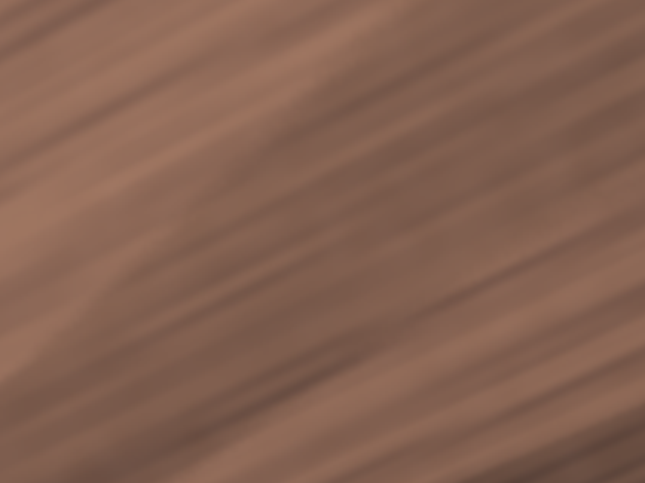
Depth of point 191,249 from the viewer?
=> Around 10.7 centimeters
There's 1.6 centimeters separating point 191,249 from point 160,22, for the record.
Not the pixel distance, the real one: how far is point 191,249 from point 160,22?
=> 1.6 centimeters
